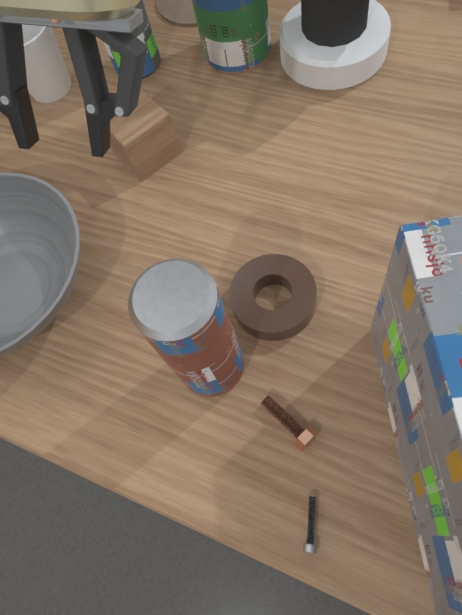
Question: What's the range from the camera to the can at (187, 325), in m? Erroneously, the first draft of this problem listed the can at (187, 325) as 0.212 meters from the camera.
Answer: 0.276 meters

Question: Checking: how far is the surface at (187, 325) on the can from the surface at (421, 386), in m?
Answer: 0.13 meters

